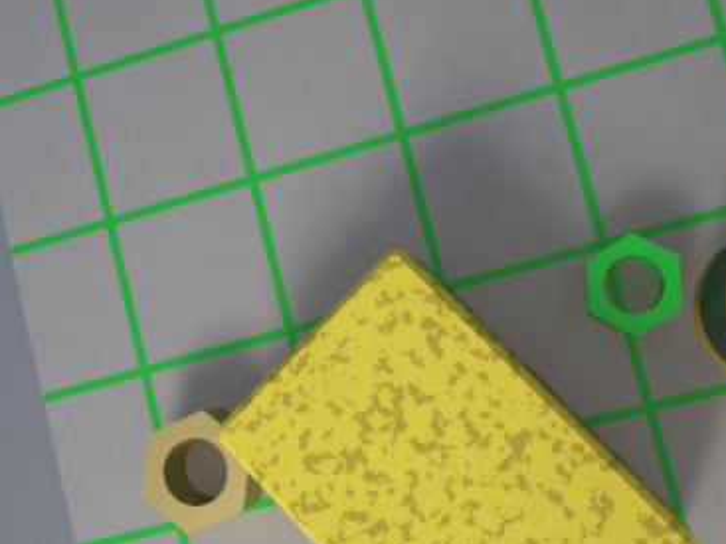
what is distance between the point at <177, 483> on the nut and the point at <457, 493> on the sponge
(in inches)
roughly 3.8 in
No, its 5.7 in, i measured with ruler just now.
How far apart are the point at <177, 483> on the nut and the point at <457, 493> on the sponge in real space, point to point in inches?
5.7 in
